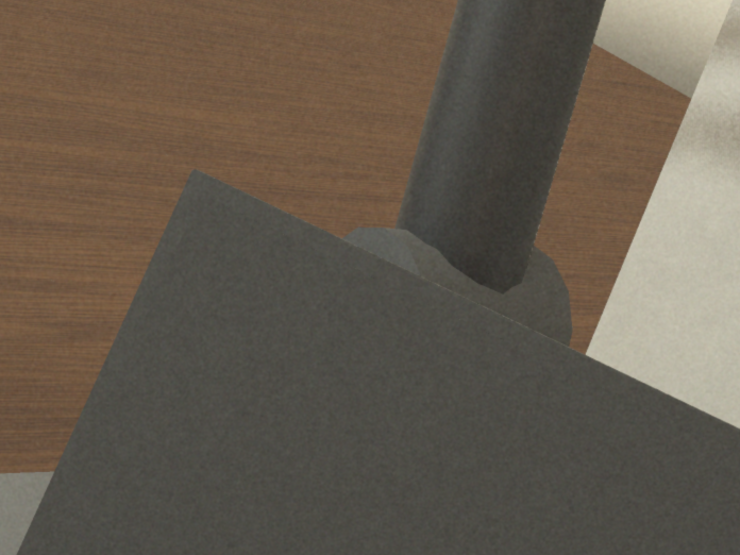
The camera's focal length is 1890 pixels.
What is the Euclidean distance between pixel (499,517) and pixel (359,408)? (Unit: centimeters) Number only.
7.6
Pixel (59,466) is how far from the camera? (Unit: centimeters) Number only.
85.2
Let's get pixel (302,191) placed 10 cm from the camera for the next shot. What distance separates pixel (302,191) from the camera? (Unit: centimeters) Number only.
380.8
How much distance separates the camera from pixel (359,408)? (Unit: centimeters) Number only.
81.6
